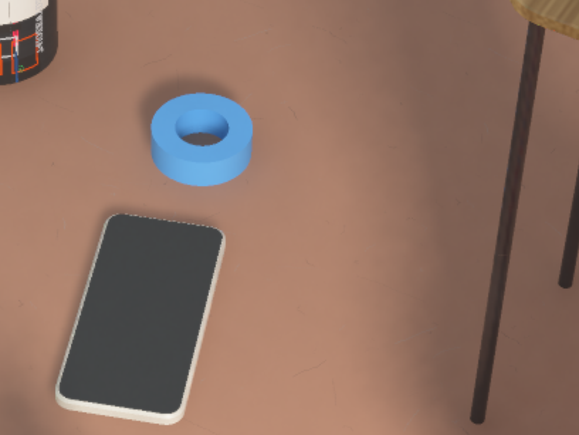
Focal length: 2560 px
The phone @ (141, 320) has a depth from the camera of 1.41 m.
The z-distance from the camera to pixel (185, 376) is 1.39 m.
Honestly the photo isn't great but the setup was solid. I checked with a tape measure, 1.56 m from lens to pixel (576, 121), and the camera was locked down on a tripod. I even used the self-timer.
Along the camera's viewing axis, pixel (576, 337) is 1.43 m out.
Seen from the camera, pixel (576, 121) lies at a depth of 1.56 m.
